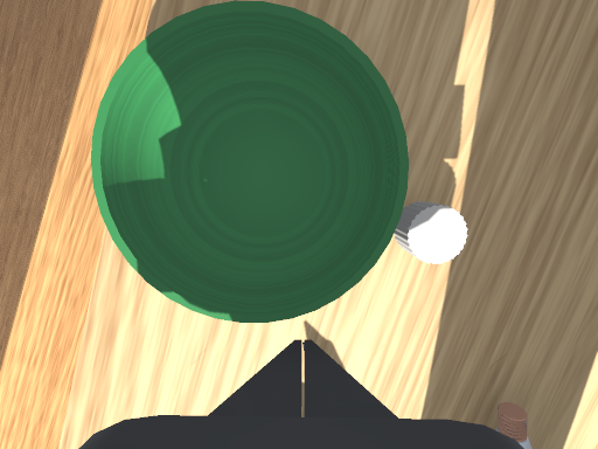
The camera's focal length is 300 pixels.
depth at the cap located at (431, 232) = 0.122 metres
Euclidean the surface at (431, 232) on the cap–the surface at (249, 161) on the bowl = 0.081 metres
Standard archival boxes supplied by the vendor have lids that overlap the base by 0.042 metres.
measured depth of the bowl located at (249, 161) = 0.13 metres
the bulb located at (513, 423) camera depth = 0.14 metres
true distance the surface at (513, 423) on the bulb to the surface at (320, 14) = 0.202 metres
